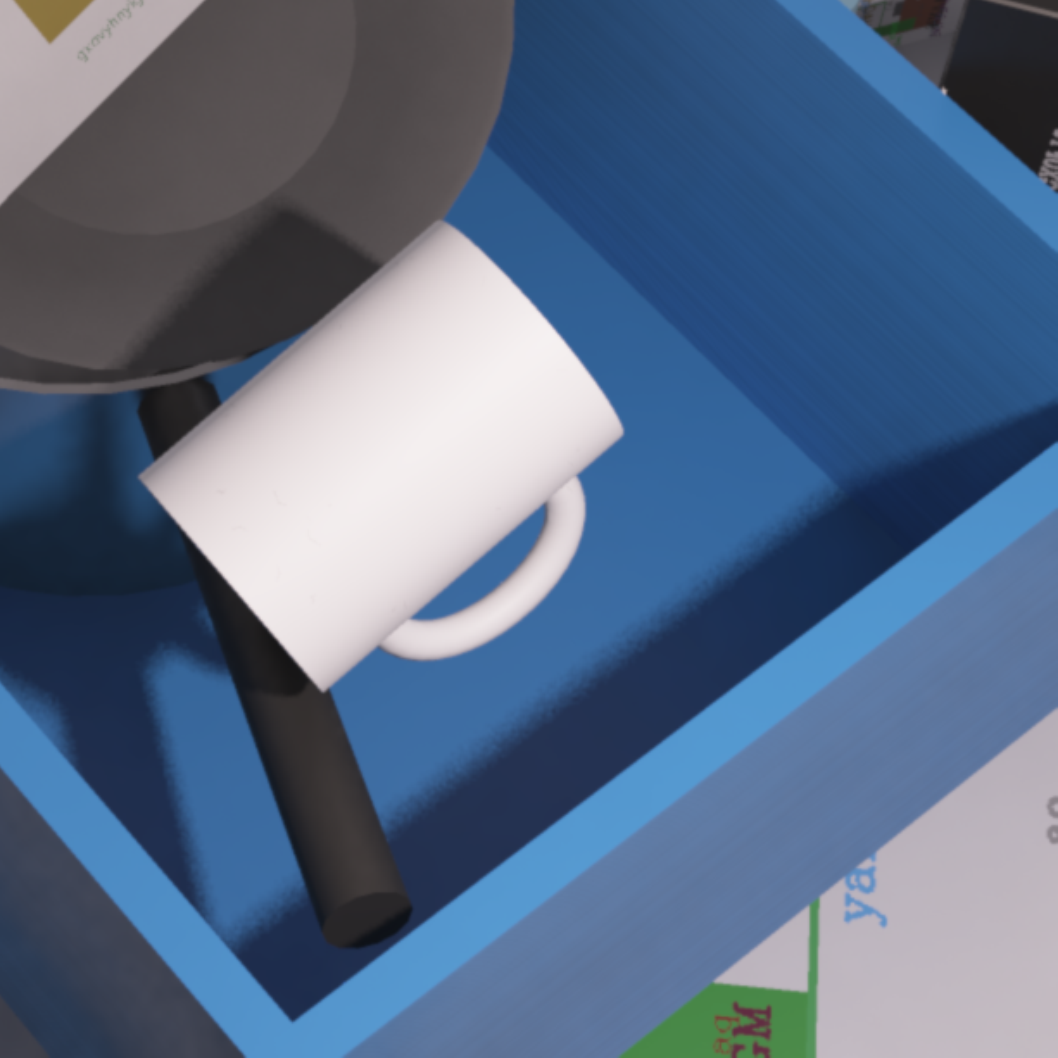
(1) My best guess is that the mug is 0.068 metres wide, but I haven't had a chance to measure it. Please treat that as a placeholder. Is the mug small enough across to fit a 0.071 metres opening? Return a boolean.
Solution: False
